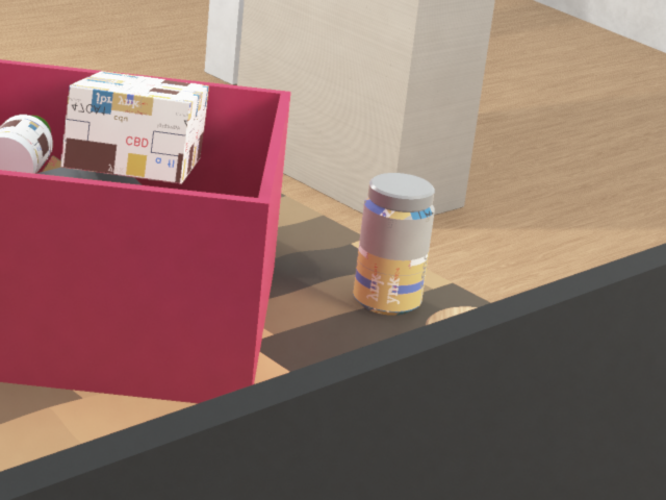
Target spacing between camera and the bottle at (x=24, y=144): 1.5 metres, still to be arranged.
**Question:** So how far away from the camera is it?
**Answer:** 1.203 metres

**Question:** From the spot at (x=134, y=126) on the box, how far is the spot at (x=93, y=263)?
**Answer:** 0.114 metres

